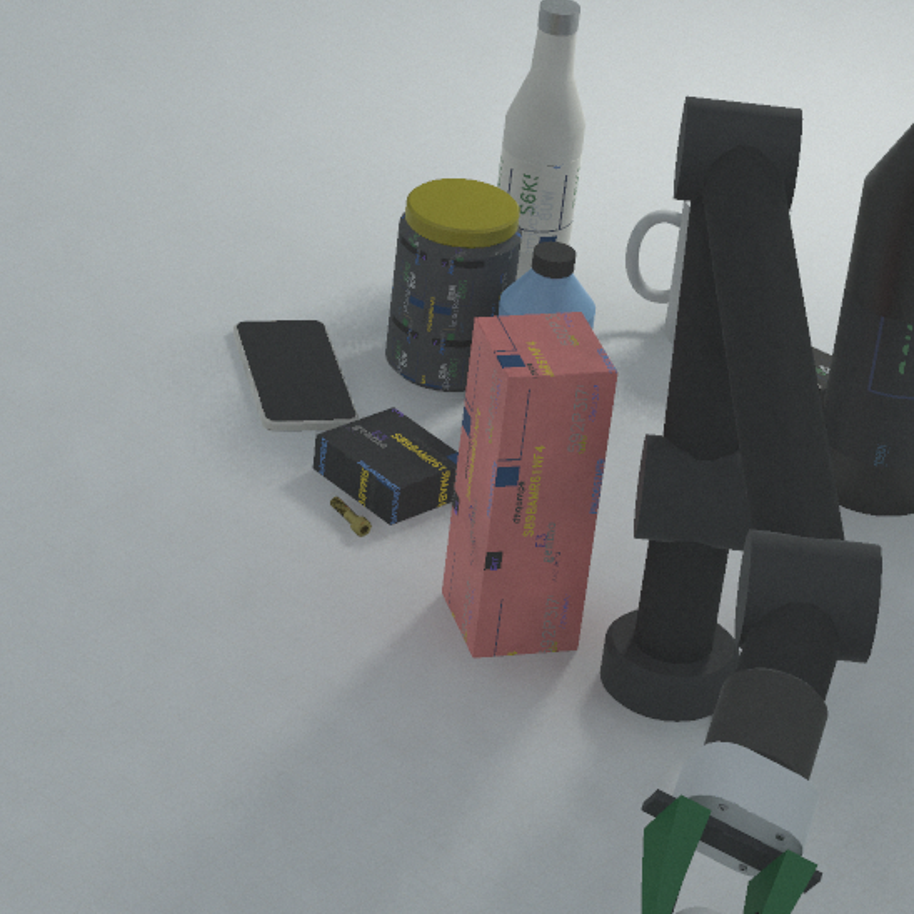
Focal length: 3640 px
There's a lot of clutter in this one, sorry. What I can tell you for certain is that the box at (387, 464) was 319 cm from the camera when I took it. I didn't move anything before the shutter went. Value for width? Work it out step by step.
Depth: about 319.0 cm, as given
Opposite edges: (340, 427), (444, 503)
Apparent span = sqrt((444 - 340)^2 + (503 - 427)^2) = 129 px
True span = depth * apparent span / focal length = 319.0 * 129 / 3640 = 11.3 cm
